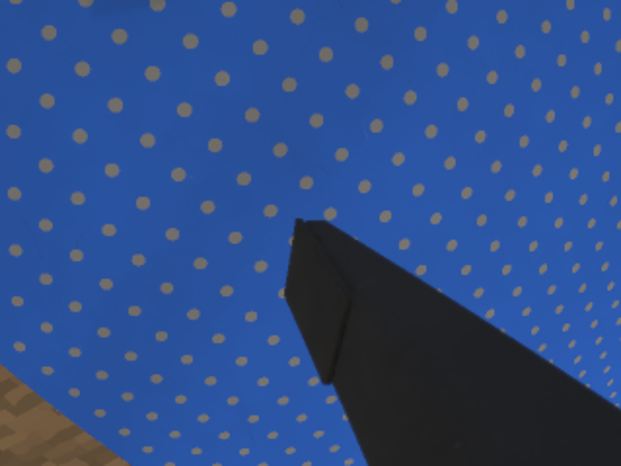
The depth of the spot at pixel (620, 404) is 416 millimeters.
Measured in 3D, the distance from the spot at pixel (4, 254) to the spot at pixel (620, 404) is 463 millimeters.
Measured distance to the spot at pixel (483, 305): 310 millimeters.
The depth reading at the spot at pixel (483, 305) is 310 millimeters.
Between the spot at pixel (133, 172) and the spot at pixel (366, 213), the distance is 108 millimeters.
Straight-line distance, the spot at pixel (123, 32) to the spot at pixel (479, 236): 199 millimeters.
